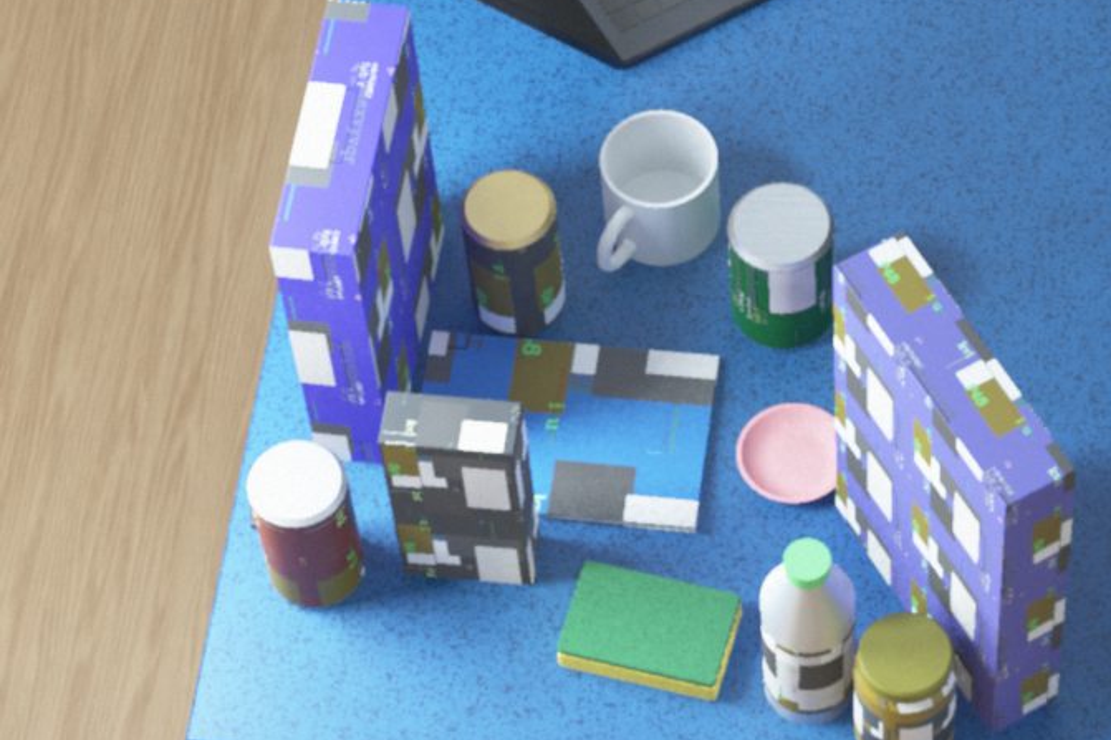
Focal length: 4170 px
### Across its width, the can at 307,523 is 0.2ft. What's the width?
0.2ft.

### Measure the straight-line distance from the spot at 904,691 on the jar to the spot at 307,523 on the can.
1.3ft.

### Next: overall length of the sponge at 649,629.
0.4ft.

